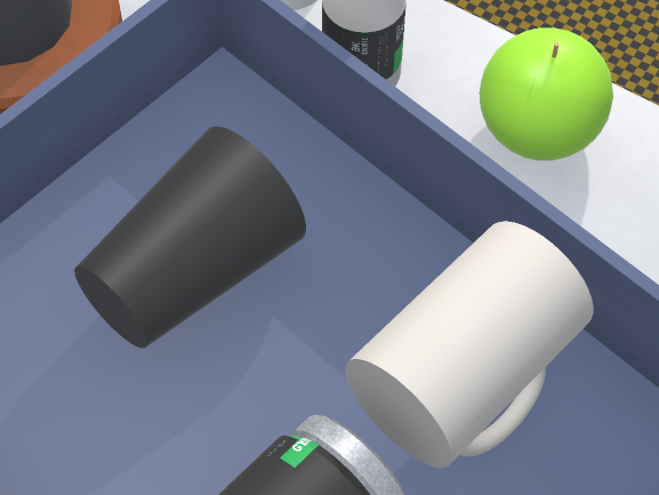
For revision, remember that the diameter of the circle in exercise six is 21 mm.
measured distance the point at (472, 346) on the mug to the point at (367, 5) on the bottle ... 223 mm
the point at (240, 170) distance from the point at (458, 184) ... 119 mm
